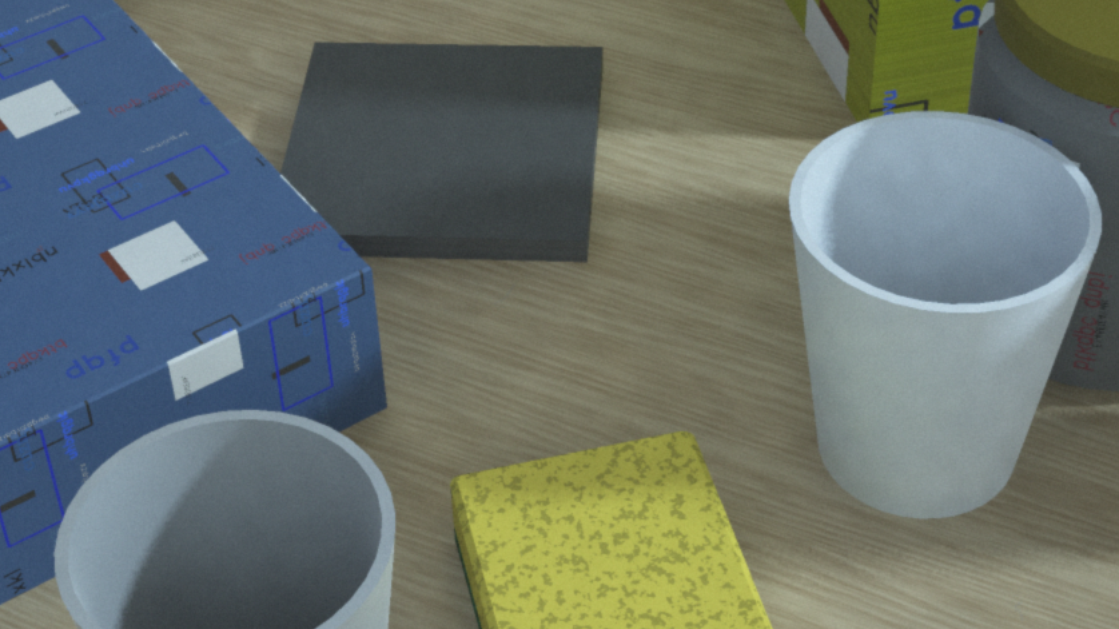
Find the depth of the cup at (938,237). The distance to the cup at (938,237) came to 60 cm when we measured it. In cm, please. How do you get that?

Depth = 60.0 cm, as given
There's nothing to calculate: the depth is 60.0 cm.
